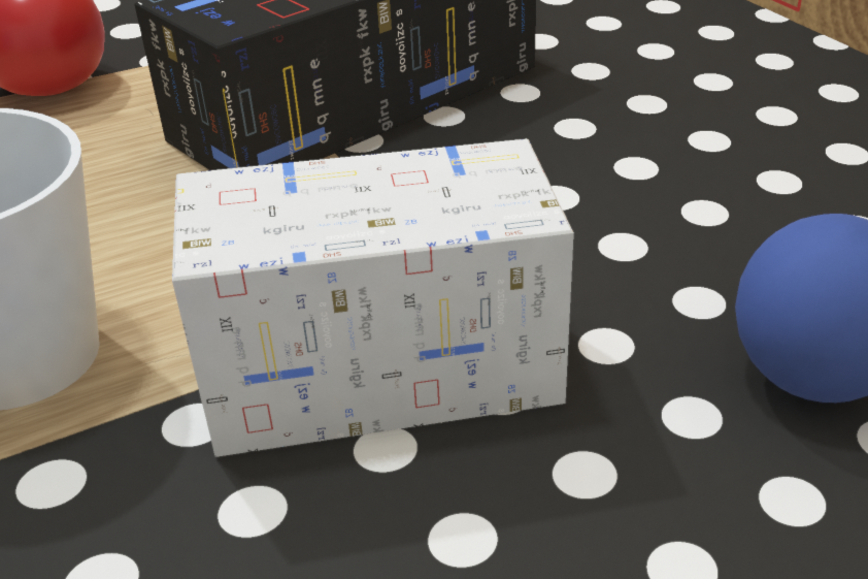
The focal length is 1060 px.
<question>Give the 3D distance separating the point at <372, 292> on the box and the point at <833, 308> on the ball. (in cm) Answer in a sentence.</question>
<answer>My estimate is 14.8 cm.</answer>
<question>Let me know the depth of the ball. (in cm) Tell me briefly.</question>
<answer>34.3 cm or so.</answer>
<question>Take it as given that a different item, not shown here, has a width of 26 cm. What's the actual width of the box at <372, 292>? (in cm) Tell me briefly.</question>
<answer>Somewhere near 12.2 cm.</answer>
